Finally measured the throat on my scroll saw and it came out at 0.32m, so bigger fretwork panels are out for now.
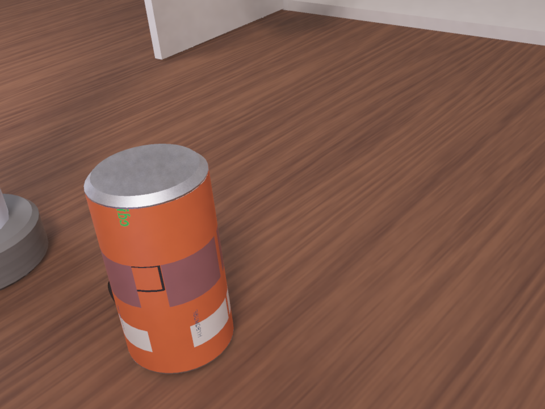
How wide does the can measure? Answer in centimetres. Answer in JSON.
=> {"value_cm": 6.3}
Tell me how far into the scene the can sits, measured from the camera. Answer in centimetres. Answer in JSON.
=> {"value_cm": 32.5}
